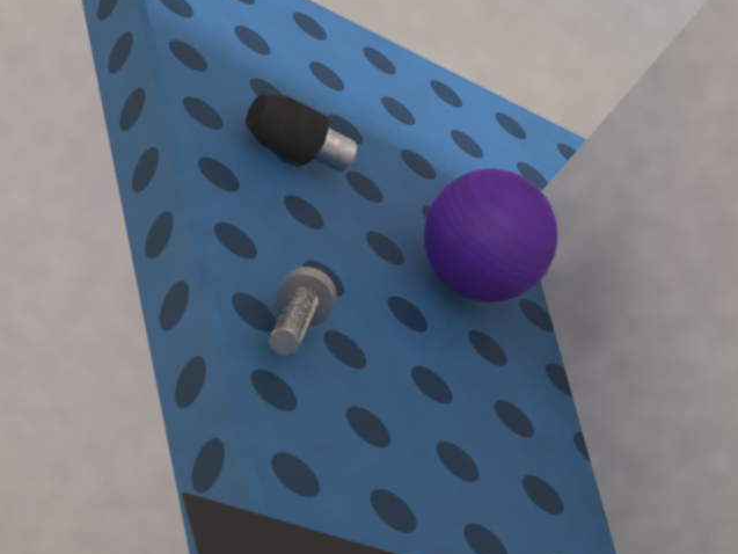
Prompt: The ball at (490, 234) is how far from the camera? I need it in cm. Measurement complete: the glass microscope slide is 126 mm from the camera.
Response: The ball at (490, 234) sits about 61.7 centimeters away.

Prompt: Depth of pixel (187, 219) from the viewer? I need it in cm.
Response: Roughly 57.7 centimeters from the viewpoint.

